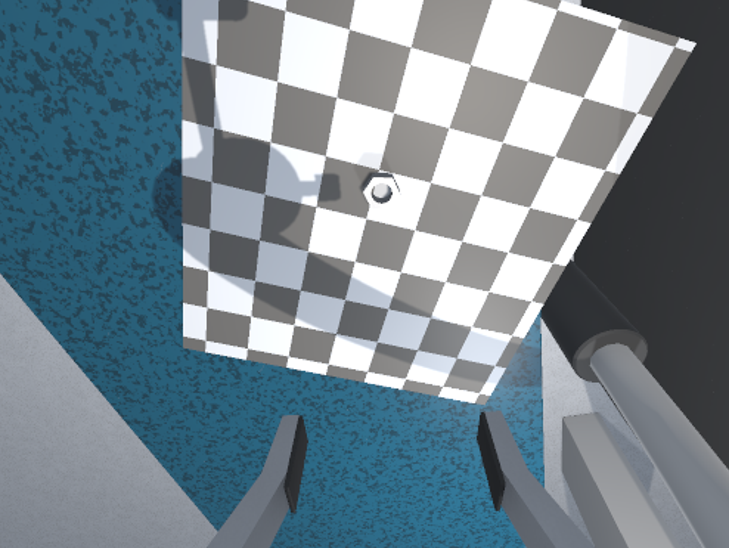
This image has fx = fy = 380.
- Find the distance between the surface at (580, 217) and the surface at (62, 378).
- roughly 1929 mm
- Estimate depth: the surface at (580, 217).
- Maybe 395 mm.
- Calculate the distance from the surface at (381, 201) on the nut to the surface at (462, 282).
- Around 142 mm.
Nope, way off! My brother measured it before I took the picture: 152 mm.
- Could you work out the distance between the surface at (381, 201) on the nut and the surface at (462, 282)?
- 152 mm
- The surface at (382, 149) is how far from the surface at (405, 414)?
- I get 412 mm.
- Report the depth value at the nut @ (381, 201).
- The depth is 406 mm.
